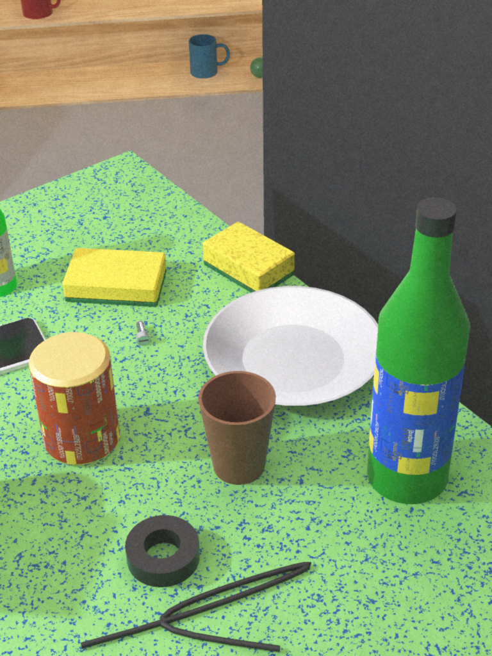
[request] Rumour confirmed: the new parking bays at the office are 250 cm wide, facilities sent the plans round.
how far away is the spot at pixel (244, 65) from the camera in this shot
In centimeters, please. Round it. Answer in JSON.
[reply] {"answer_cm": 326}
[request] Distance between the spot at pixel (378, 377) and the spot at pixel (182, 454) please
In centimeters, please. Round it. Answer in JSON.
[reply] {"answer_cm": 23}
